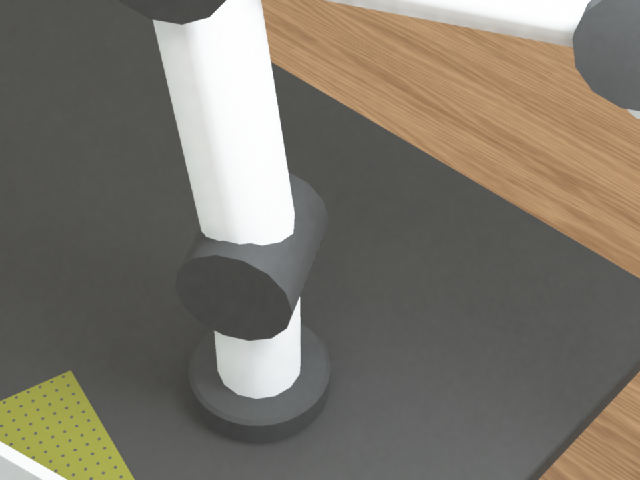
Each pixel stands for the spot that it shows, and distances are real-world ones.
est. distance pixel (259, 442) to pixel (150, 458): 10.3 cm
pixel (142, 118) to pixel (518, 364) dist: 55.2 cm
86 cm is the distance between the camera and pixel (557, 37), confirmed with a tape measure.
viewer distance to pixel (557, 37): 86 cm
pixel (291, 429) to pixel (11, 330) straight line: 31.5 cm
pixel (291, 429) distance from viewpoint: 118 cm
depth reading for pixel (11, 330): 128 cm
